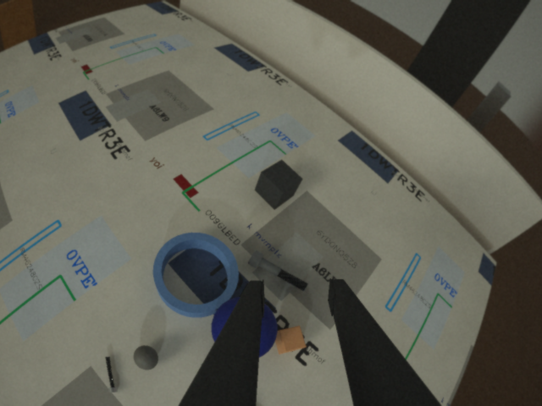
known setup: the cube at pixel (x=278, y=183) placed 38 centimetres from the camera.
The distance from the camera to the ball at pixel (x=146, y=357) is 23.9 centimetres.
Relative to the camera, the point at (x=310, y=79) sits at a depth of 65.9 centimetres.
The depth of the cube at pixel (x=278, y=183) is 38 centimetres.
